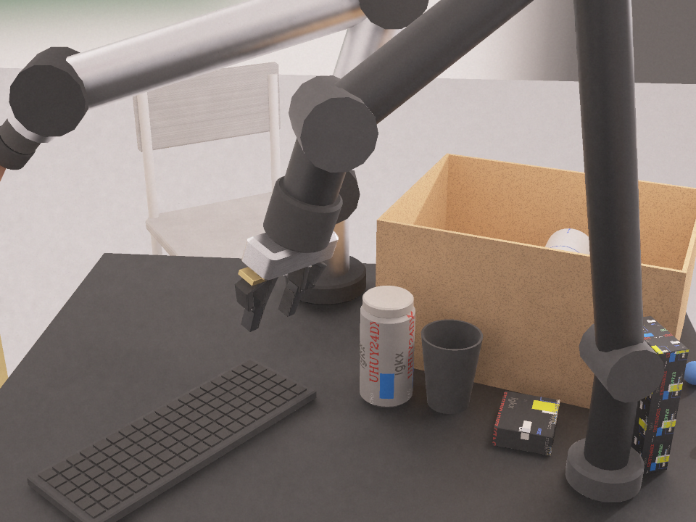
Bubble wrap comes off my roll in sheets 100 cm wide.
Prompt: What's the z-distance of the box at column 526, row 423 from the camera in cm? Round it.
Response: I'd say 117 cm.

